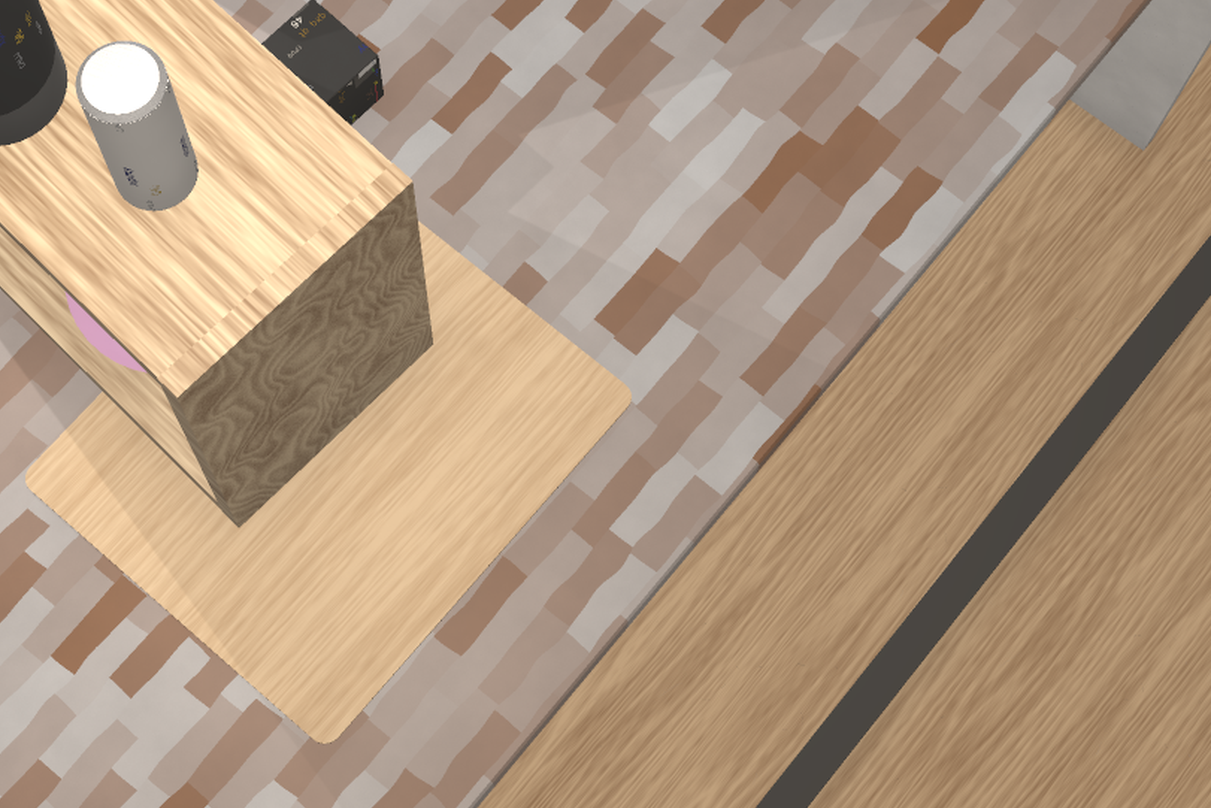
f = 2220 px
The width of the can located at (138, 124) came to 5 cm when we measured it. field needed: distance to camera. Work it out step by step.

Physical size = 5.0 cm (given)
Edge pixels: (97, 140), (180, 111)
Size in the image = √((180 - 97)² + (140 - 111)²) = 88 px
Distance = focal length · physical size / size in the image = 2220 · 5.0 / 88 = 126.1 cm
